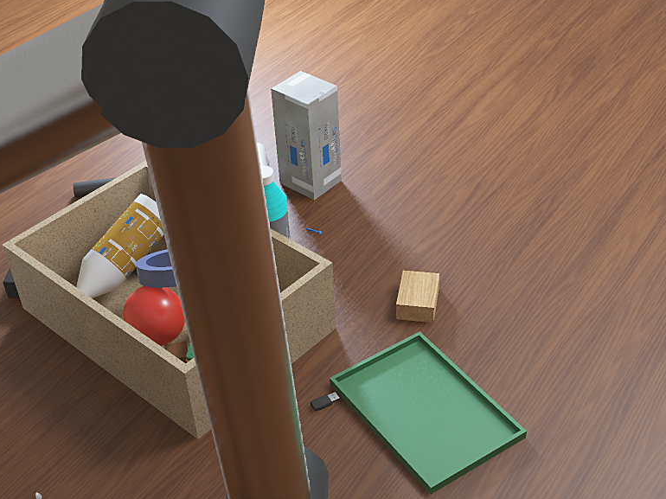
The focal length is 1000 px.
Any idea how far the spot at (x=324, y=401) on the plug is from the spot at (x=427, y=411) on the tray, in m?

~0.13 m.

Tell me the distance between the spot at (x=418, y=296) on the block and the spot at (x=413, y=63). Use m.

~0.7 m.

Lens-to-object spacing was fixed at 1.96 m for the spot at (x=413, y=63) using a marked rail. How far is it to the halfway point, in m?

0.98 m.

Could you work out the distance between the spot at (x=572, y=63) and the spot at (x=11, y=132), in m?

~1.49 m.

